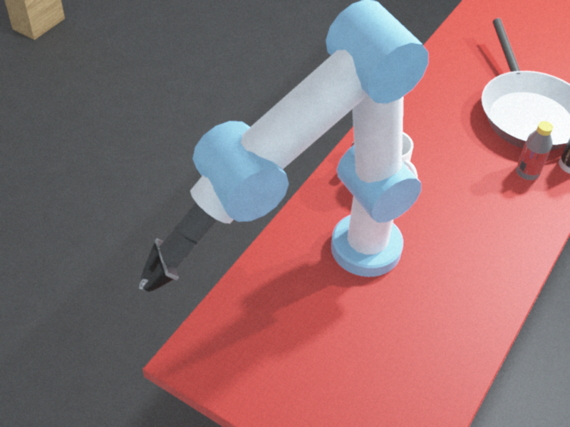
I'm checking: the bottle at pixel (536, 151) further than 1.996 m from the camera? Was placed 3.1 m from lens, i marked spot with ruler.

yes

